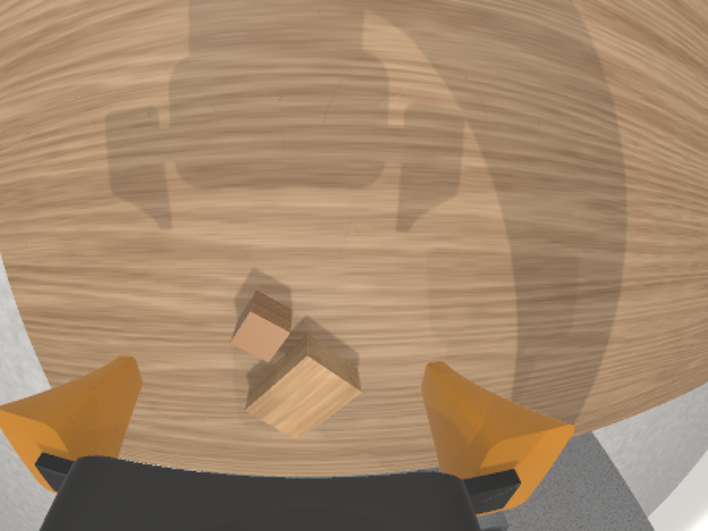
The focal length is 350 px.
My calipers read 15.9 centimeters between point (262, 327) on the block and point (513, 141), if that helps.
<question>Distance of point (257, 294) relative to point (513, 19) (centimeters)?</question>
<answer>19.8</answer>
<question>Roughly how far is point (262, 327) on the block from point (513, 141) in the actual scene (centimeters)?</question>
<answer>15.9</answer>
